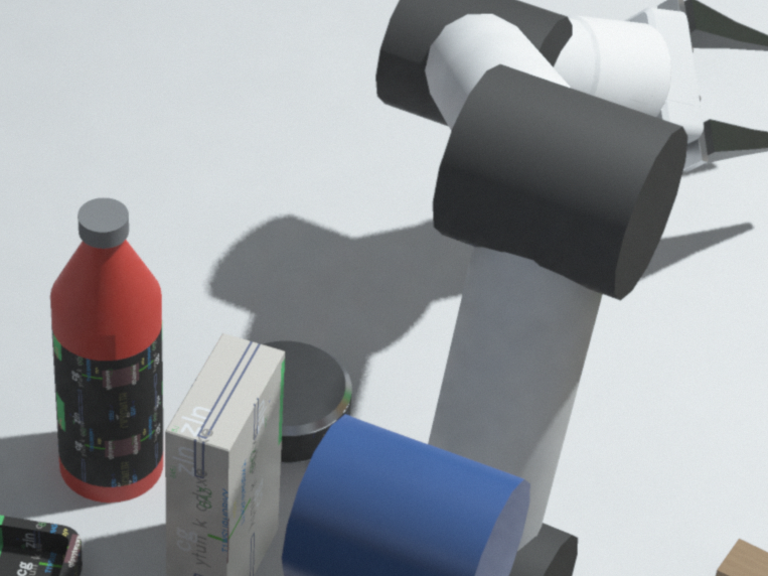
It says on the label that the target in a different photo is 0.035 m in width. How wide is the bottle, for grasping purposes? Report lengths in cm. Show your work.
Depth: about 152.4 cm
Edge pixels: (52, 351), (162, 349)
Size in pixels = sqrt((162 - 52)^2 + (351 - 349)^2) = 110 px
Focal length: about 2510 px
Physical size = depth * size in pixels / focal length = 152.4 * 110 / 2510 = 6.7 cm
